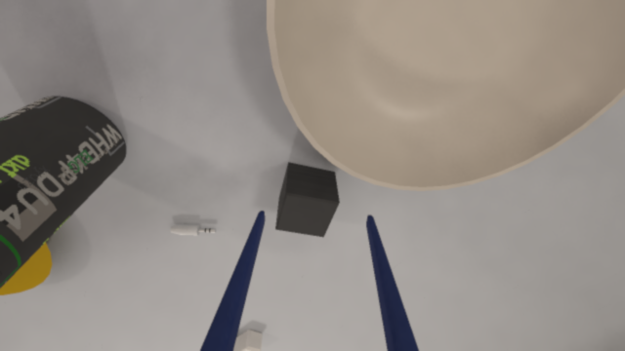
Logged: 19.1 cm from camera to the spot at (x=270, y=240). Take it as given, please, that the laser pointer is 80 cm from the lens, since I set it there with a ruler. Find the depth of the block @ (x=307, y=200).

13 cm

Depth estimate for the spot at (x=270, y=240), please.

19.1 cm

